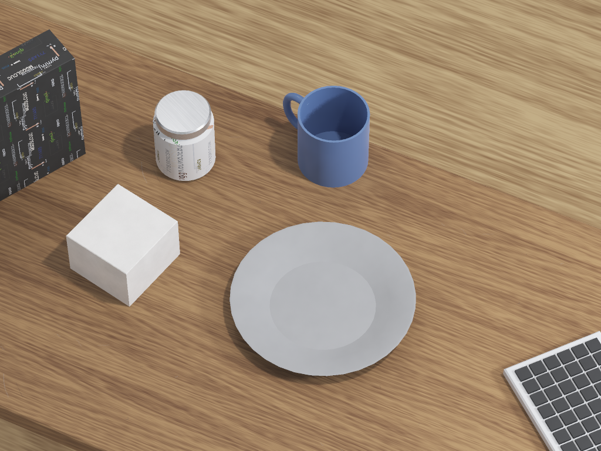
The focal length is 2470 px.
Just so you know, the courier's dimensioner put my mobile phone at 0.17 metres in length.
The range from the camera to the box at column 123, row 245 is 3 metres.
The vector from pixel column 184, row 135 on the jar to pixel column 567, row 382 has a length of 0.6 metres.
